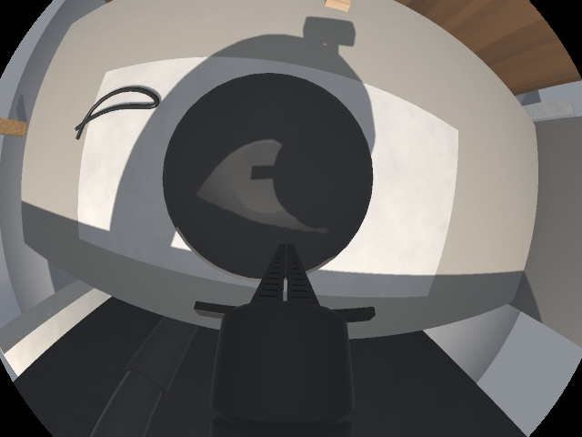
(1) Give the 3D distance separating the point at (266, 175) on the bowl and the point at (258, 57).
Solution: 141 millimetres.
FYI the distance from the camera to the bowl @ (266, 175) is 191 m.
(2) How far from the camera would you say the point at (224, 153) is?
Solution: 181 millimetres.
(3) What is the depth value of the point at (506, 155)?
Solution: 223 millimetres.
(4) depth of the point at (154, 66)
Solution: 160 millimetres.
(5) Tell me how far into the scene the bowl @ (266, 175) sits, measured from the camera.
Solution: 191 m can't be right. It looks like about 191 millimetres.
